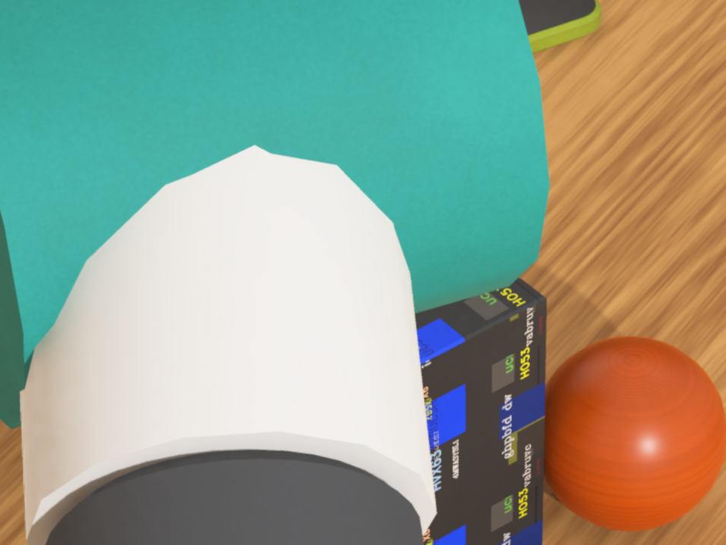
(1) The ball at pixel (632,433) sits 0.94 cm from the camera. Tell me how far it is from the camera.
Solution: It looks closer to 0.94 m, so I'd double-check that 0.94 cm.
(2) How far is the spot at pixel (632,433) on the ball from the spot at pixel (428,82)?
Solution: Roughly 0.47 m in a straight line.
